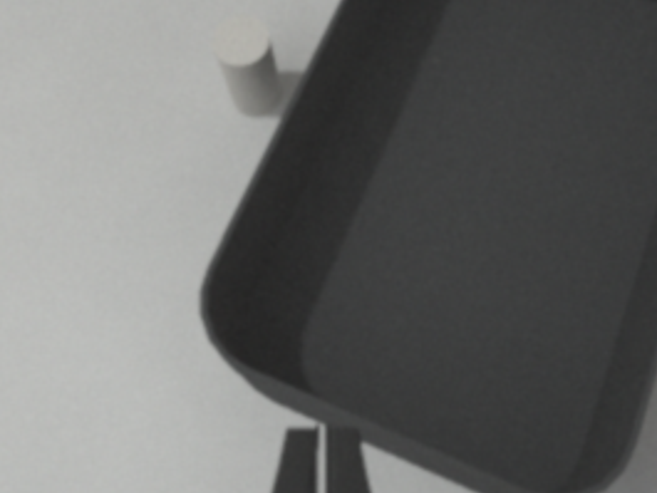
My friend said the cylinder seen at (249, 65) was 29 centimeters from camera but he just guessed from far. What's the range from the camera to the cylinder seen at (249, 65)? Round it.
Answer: 30 centimeters
